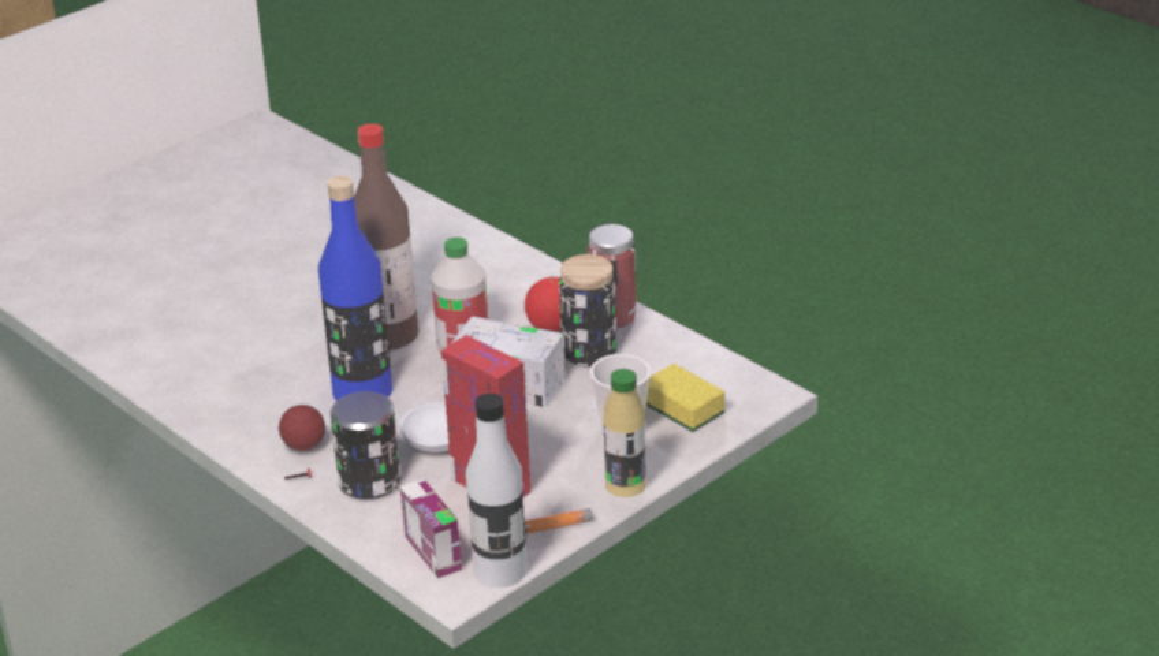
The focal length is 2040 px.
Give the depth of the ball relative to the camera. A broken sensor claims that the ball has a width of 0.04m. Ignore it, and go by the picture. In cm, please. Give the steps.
Actual size ~ 5.3 cm
Edges: (279, 427), (324, 427)
Size in the image = 324 - 279 = 45 px
Depth = focal length * actual size / size in the image = 2040 * 5.3 / 45 = 240.3 cm
